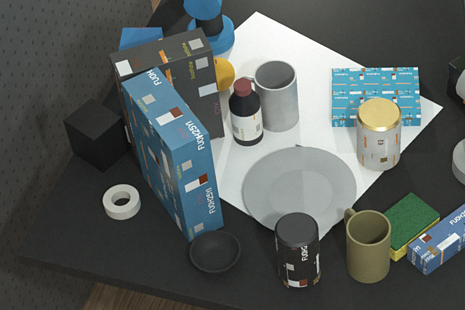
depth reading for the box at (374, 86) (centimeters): 197
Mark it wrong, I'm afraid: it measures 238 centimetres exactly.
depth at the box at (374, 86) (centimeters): 238
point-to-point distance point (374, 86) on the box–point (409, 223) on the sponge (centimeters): 38
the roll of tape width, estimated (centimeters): 7
